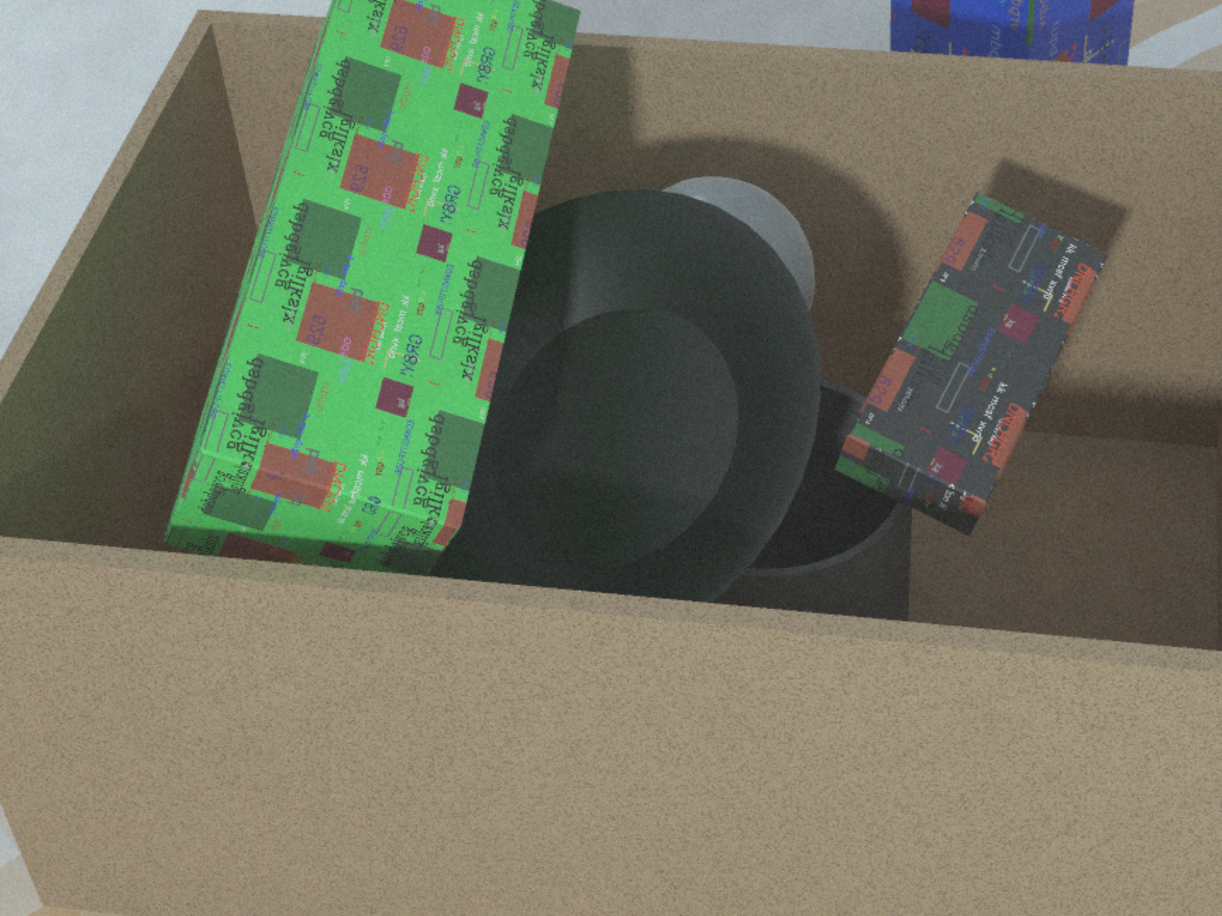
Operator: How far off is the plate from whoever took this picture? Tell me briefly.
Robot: Around 70.6 cm.
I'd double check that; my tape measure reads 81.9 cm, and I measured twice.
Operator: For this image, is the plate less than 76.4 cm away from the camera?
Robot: No.
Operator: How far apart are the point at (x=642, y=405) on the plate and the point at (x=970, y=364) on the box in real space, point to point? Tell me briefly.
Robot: Straight line: 11.8 cm.
